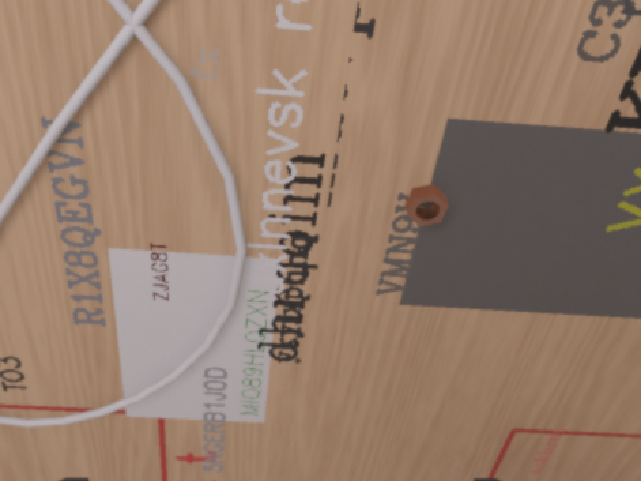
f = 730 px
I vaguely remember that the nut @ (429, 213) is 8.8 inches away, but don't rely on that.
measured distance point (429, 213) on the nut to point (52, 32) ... 5.5 inches
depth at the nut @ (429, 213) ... 10.5 inches
